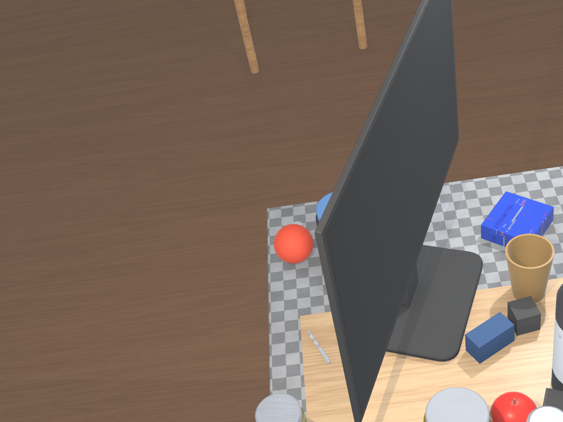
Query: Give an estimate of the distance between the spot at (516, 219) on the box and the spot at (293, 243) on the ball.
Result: 0.367 m
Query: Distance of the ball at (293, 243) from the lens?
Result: 1.459 m
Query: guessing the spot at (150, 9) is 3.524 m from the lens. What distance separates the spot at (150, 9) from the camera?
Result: 3.478 m
